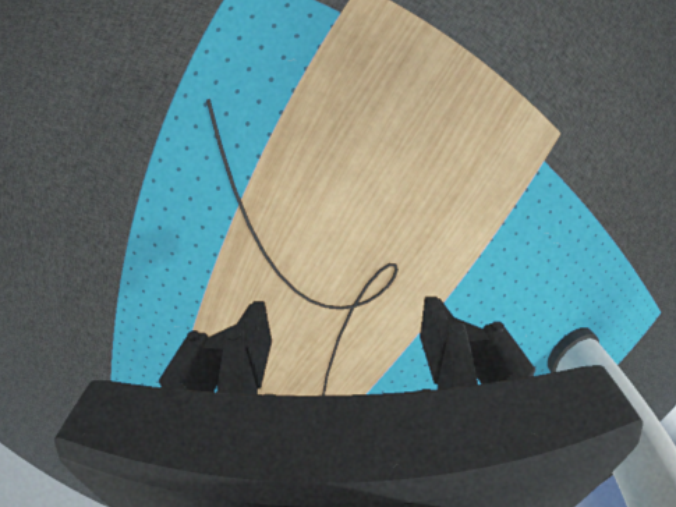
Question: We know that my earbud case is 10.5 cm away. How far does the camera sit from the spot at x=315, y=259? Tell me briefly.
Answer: 31.1 cm, roughly.

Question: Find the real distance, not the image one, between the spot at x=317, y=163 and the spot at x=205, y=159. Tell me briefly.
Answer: ~9.9 cm

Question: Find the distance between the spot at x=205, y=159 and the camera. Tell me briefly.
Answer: Roughly 26.5 cm from the viewpoint.

